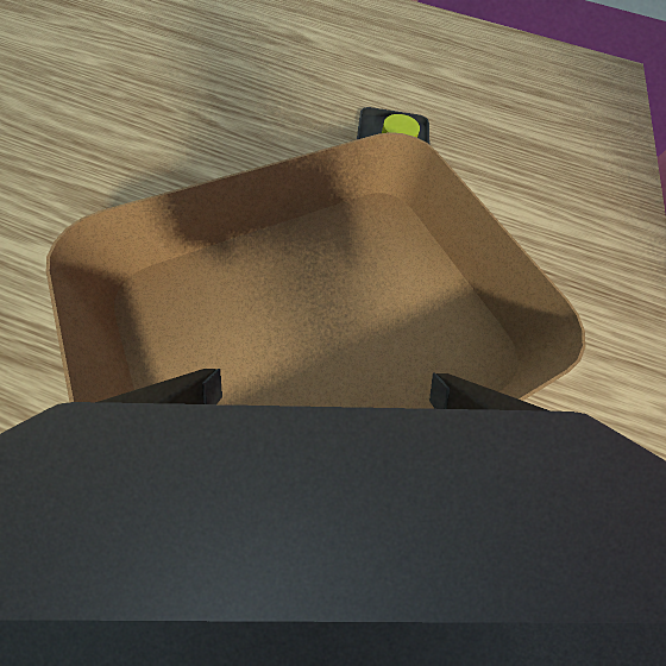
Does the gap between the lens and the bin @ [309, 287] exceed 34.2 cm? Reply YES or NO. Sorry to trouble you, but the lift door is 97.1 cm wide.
NO
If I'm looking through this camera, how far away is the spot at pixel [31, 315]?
About 24 cm
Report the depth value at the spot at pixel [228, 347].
About 23.9 cm
